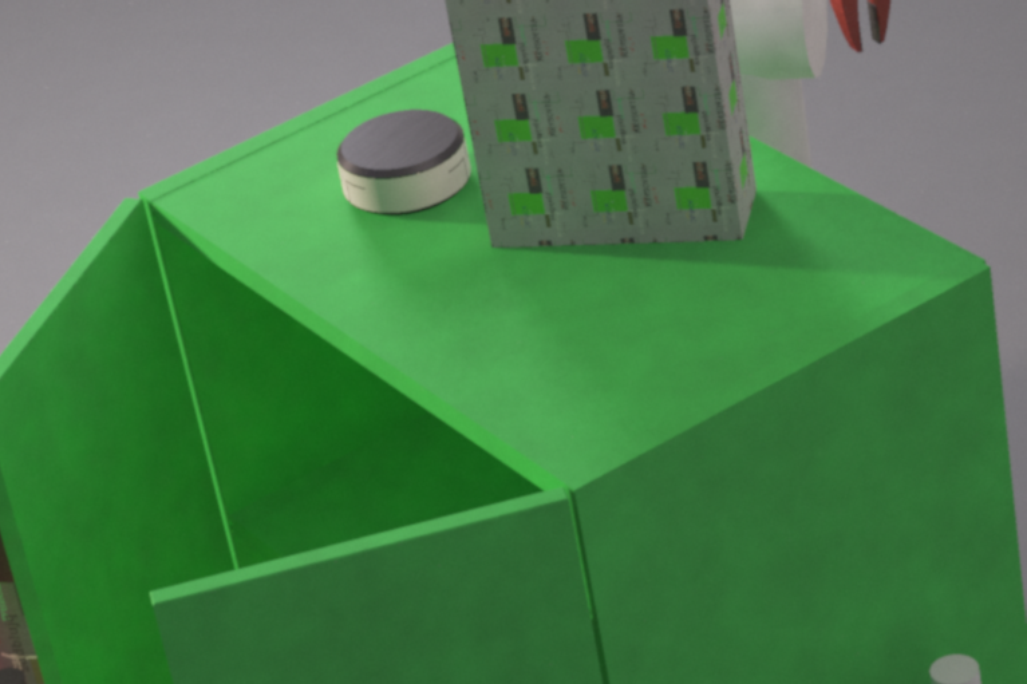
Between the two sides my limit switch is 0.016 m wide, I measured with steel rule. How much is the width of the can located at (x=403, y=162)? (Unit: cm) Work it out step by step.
Distance from the camera ≈ 239.5 cm
Edge pixels: (341, 175), (466, 150)
Apparent size = √((466 − 341)² + (175 − 150)²) = 127 px
Focal length ≈ 3690 px
Physical size = distance from the camera × apparent size ÷ focal length = 239.5 × 127 ÷ 3690 = 8.2 cm
